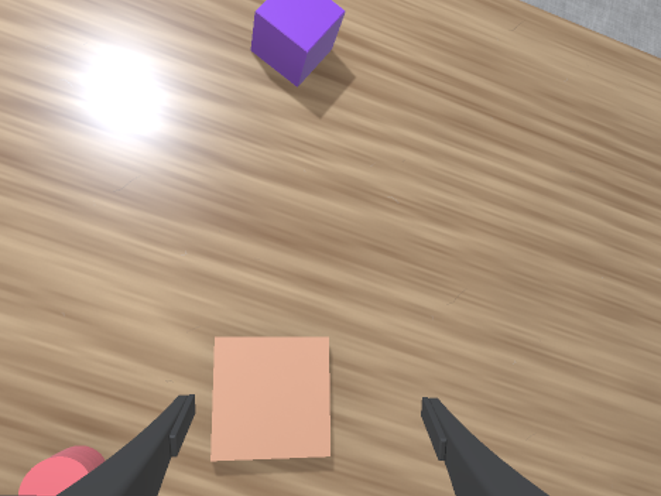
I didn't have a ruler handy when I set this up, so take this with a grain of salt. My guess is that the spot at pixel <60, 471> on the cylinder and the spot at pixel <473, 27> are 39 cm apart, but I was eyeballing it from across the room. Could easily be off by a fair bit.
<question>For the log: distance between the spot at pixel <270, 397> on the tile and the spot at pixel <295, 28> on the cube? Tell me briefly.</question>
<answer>It comes to 16.1 cm.</answer>
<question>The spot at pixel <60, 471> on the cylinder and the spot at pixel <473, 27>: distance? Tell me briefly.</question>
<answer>28.7 cm</answer>
